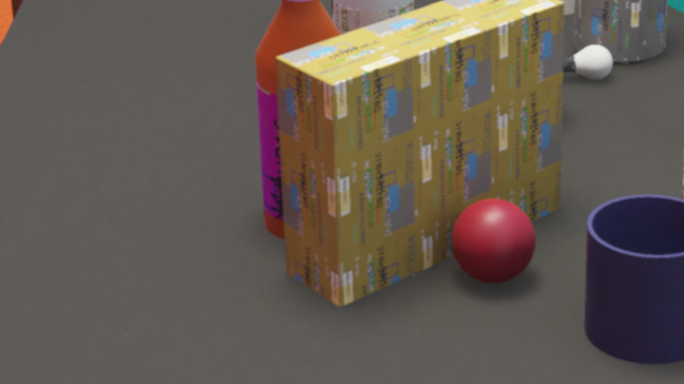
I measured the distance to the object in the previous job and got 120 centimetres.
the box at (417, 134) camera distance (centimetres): 124.3
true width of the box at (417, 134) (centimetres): 15
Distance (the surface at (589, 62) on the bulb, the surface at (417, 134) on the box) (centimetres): 34.7
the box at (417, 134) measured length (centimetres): 21.4
